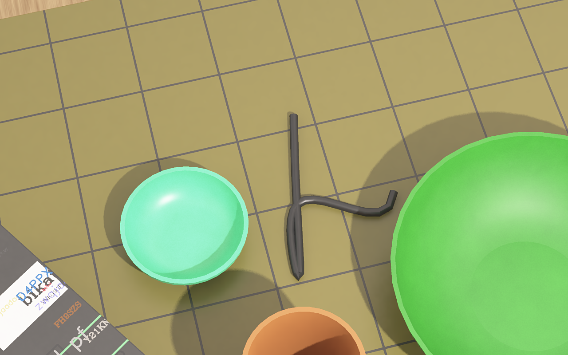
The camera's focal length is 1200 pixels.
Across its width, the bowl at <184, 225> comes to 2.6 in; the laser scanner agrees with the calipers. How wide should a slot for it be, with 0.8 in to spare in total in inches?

3.4

